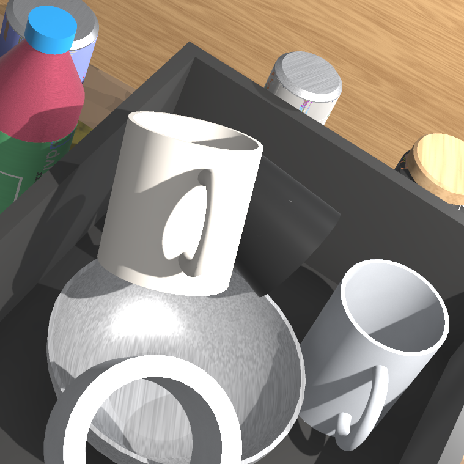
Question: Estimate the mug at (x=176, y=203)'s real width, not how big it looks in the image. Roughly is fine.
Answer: About 8 centimeters

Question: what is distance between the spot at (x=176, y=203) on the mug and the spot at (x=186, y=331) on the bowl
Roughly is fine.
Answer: About 17 centimeters

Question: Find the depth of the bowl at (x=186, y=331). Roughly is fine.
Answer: About 76 centimeters

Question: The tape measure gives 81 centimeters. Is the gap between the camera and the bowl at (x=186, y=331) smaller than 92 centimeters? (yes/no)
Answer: Yes

